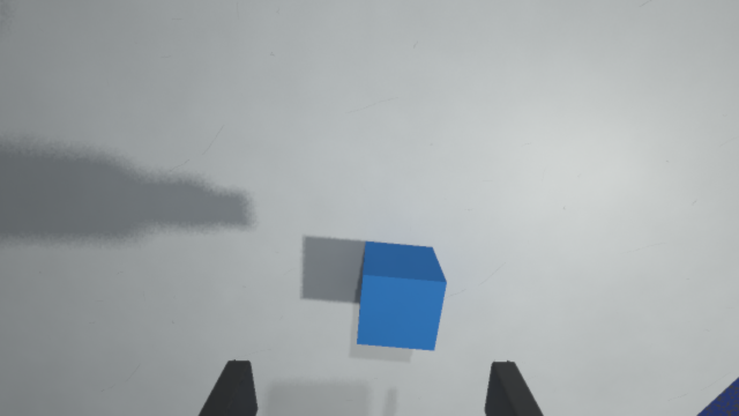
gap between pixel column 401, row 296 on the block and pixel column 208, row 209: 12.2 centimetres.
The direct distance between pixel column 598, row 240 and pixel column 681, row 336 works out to 9.6 centimetres.
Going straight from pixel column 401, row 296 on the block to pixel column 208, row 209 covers 12.2 centimetres.
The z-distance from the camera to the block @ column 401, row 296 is 15.6 centimetres.
